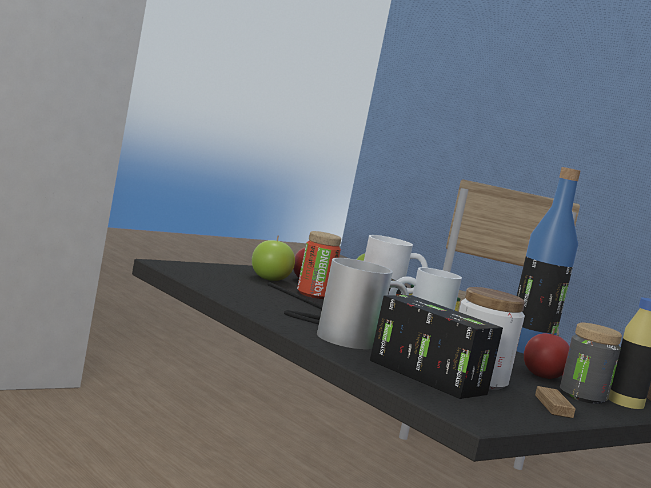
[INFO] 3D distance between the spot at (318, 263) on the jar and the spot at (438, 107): 4.73 m
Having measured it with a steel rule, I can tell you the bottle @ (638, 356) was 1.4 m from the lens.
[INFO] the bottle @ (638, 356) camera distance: 1.4 m
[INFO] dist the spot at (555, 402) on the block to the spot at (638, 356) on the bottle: 0.17 m
